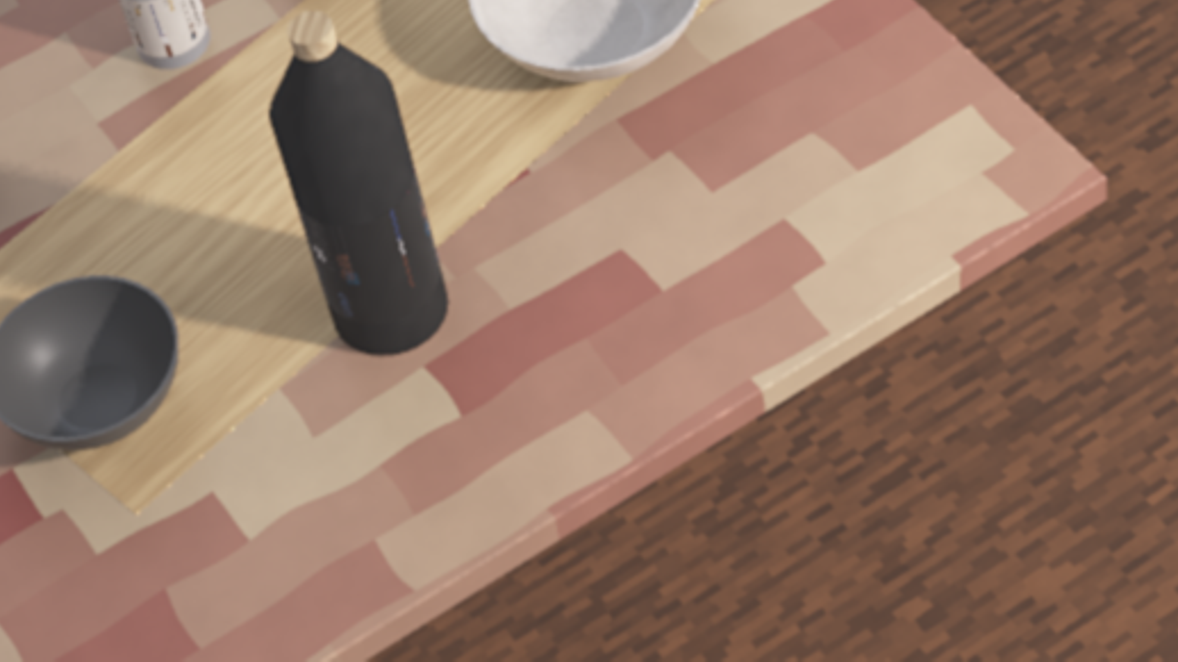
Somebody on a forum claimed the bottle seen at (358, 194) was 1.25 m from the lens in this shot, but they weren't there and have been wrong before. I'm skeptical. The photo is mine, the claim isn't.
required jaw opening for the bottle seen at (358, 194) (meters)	0.08
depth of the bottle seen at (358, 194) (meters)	1.92
